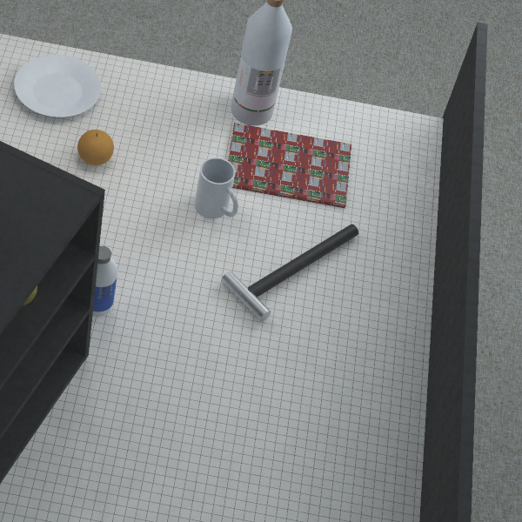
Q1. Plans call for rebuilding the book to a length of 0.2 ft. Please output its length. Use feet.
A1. Along its longest axis, the book measures 0.8 ft.

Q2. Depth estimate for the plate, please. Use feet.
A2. Measured from the camera, the plate is 9.4 ft away.

